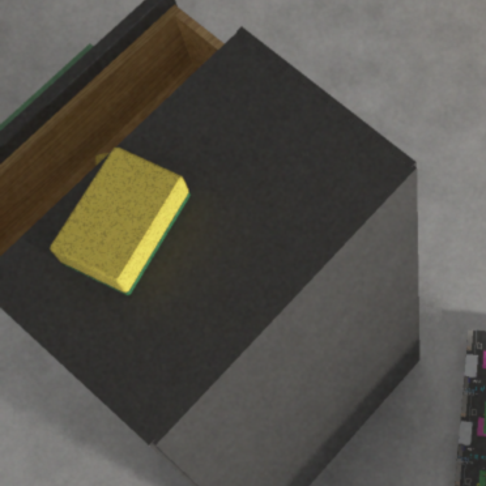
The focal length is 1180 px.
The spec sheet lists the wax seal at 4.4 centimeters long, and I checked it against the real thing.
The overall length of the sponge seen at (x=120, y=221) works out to 9.7 centimeters.
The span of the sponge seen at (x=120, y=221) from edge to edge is 6.7 centimeters.
